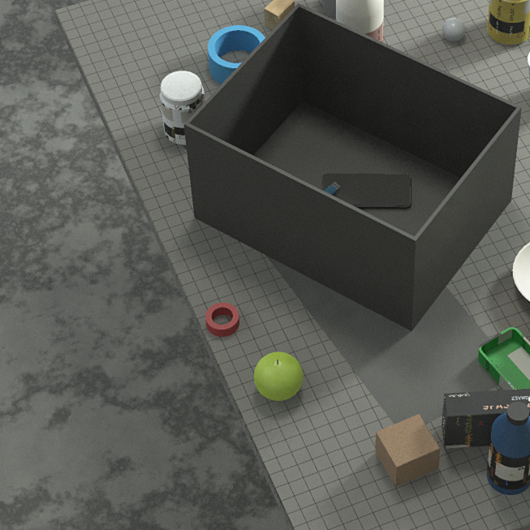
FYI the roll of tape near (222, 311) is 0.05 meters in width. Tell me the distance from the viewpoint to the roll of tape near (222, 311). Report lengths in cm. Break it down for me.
Real size = 5.0 cm (your figure)
Endpoints: (205, 319), (239, 319)
Size in pixels = 239 - 205 = 34 px
Focal length ~ 1770 px
Distance from the camera = focal length * real size / size in pixels = 1770 * 5.0 / 34 = 260.3 cm
